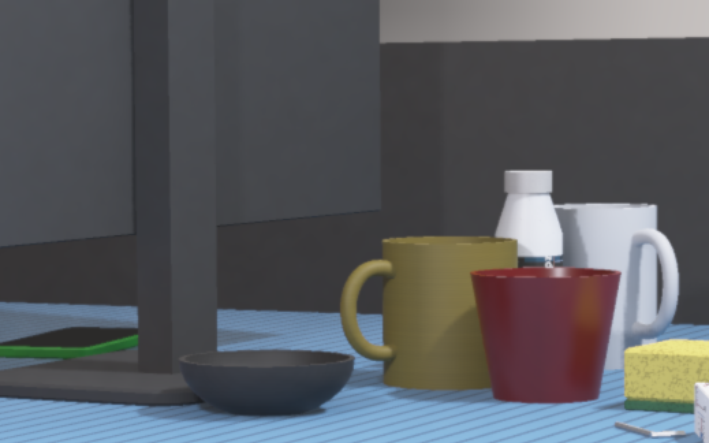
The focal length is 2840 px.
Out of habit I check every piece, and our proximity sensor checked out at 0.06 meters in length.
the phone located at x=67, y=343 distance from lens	1.99 meters
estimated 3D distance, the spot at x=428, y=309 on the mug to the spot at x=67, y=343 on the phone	0.34 meters
